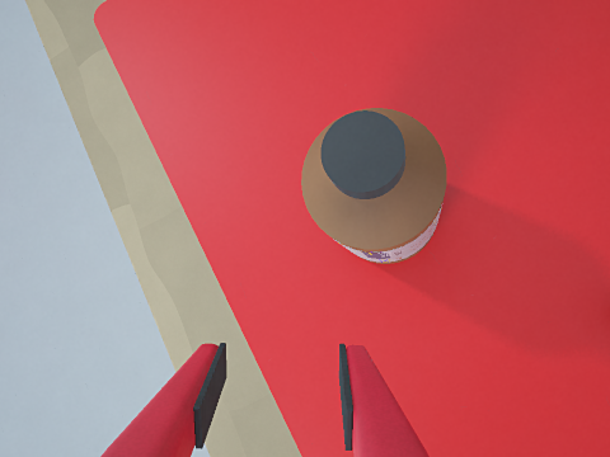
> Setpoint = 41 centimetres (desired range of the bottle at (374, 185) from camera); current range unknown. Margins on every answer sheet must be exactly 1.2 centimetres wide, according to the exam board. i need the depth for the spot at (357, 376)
13.4 centimetres
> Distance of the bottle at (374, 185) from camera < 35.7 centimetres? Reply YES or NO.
YES
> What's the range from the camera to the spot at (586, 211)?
27.8 centimetres
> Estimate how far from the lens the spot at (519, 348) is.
27.6 centimetres
